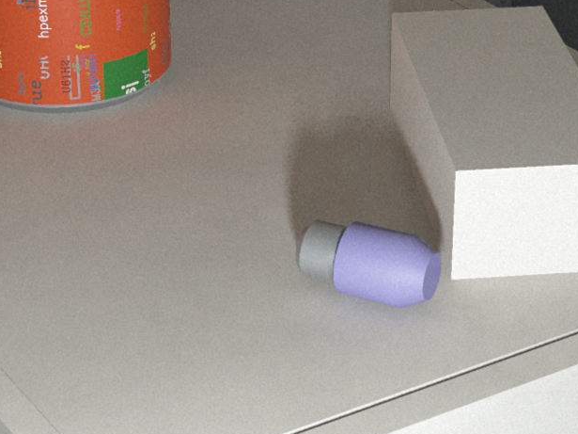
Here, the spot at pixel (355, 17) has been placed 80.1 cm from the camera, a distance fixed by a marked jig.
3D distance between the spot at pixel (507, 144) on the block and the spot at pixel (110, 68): 16.8 cm
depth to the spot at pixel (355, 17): 80.1 cm
